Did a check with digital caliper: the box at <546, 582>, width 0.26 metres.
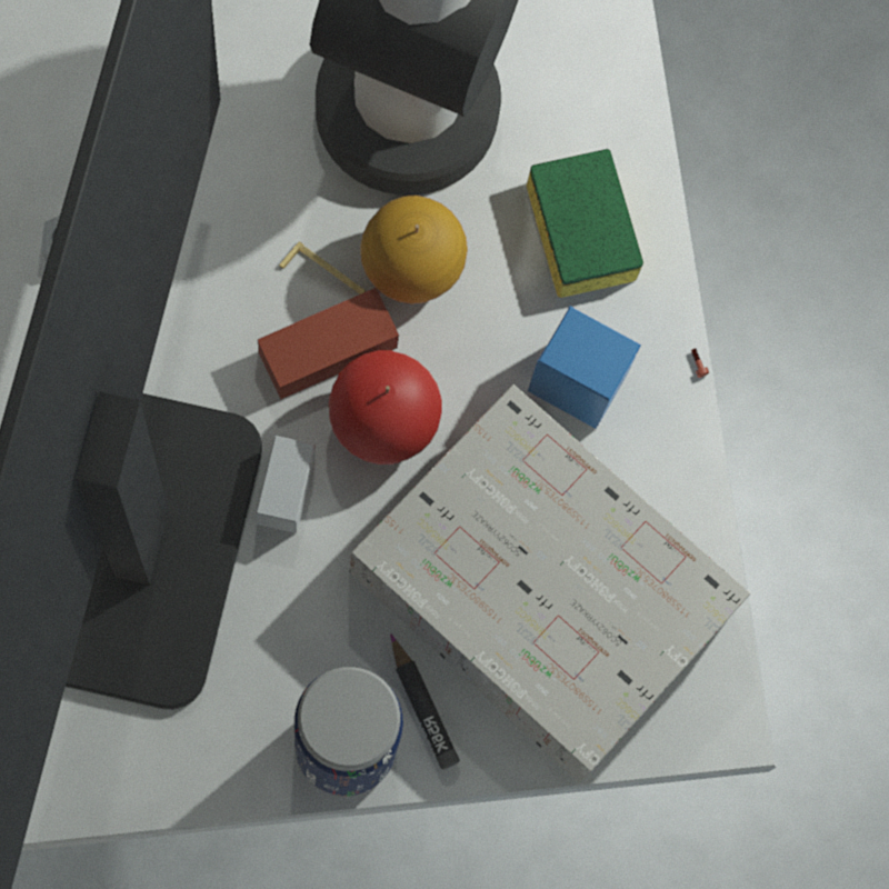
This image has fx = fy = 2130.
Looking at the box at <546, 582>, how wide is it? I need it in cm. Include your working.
True span = 26.0 cm (from the question)
No estimate is needed, so the answer is 26.0 cm.
